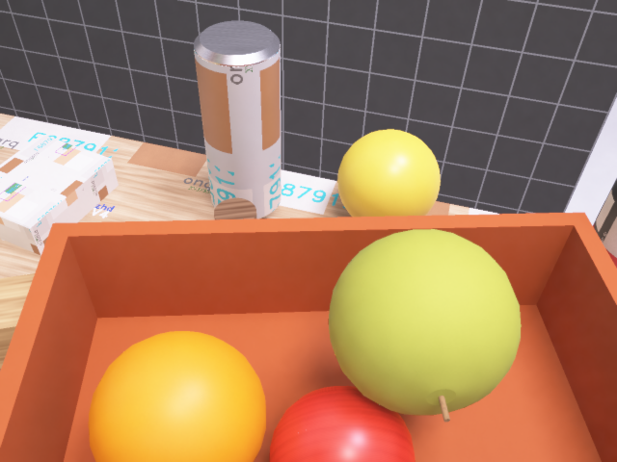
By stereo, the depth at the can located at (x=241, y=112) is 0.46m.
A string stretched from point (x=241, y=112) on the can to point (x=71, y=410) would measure 0.24m.
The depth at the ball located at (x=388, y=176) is 0.48m.
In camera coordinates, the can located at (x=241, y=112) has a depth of 0.46m.
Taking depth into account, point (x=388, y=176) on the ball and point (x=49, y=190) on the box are 0.29m apart.
